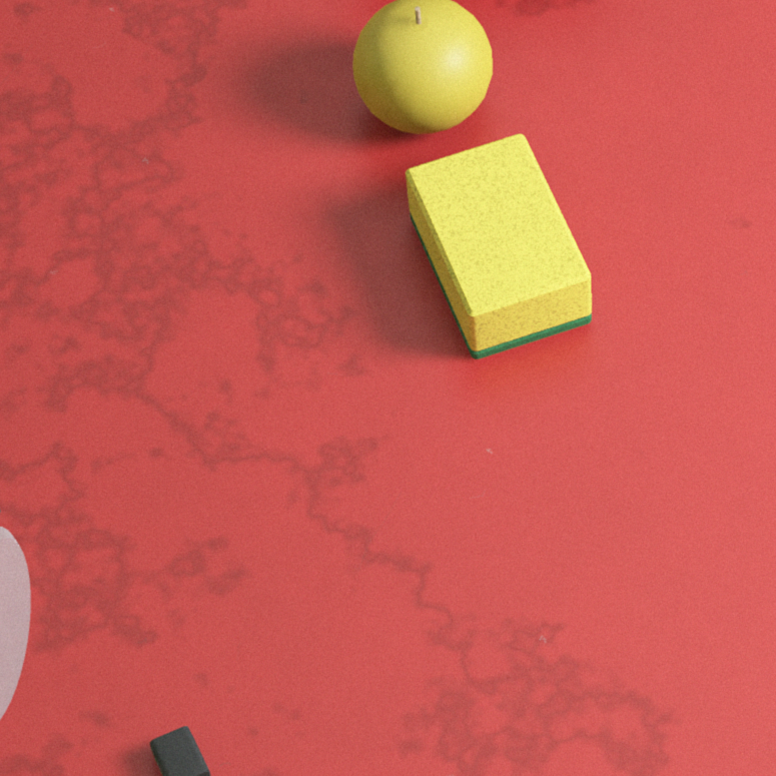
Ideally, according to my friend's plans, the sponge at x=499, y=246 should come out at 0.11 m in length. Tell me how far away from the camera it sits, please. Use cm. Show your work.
Physical size ≈ 9.7 cm
Edges: (459, 154), (541, 339)
Size in pixels = √((541 - 459)² + (339 - 154)²) = 202 px
Focal length ≈ 3150 px
Distance from the camera = focal length · physical size / size in pixels = 3150 · 9.7 / 202 = 151.3 cm
